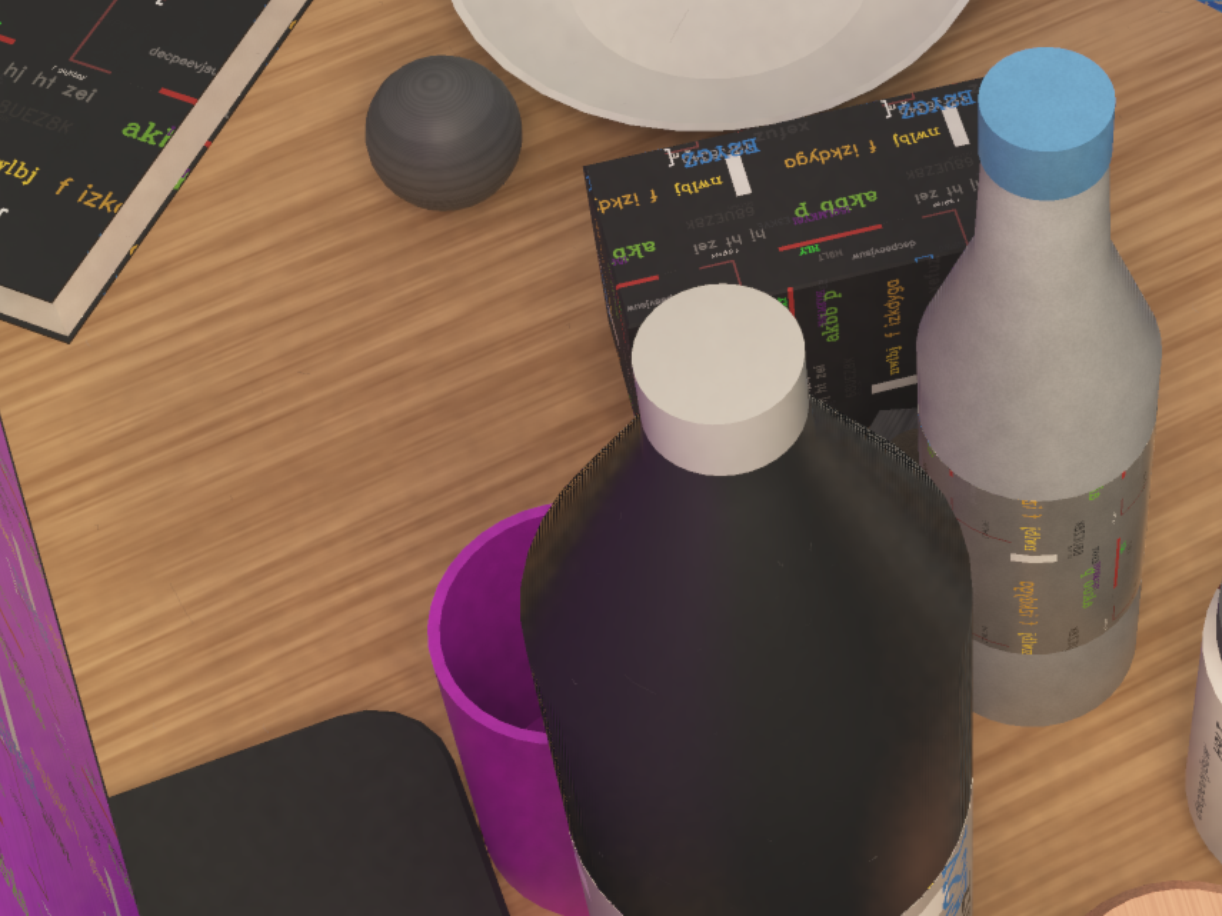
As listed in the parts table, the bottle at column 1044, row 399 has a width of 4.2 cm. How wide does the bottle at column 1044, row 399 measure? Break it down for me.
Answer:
Physical size = 4.2 cm (your figure)
No estimate is needed, so the answer is 4.2 cm.
